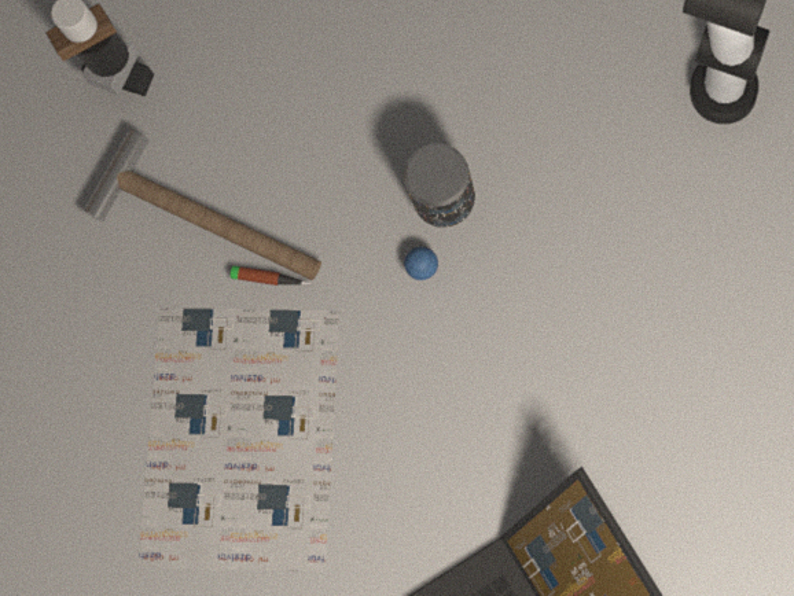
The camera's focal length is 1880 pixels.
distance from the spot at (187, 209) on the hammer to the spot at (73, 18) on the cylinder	27 centimetres.
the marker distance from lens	218 centimetres.
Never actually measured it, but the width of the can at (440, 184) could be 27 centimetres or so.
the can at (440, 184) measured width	7 centimetres.
